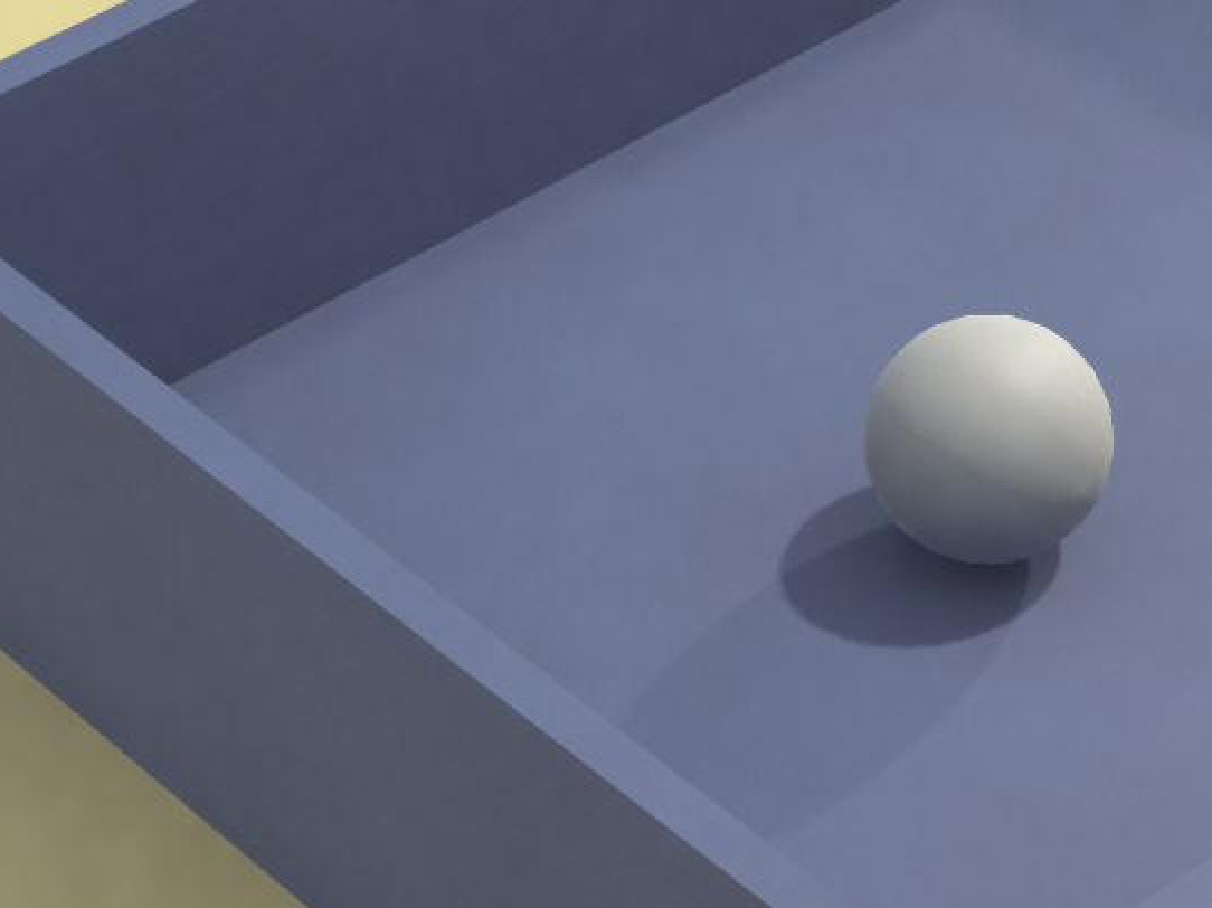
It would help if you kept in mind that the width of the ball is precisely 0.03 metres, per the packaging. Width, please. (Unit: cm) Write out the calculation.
Physical size ≈ 3.0 cm, as given
There's nothing to calculate: the width is 3.0 cm.
